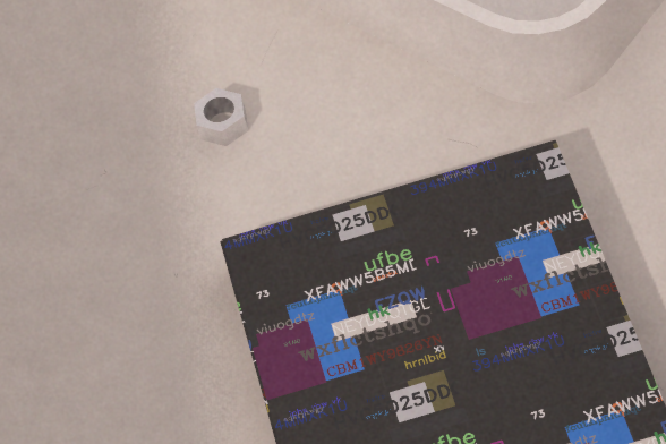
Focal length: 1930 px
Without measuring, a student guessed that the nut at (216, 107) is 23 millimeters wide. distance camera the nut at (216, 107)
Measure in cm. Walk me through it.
Actual size ≈ 1.9 cm
Edges: (197, 120), (245, 114)
Size in pixels = sqrt((245 - 197)^2 + (120 - 114)^2) = 48 px
Distance from the camera = focal length * actual size / size in pixels = 1930 * 1.9 / 48 = 76.4 cm
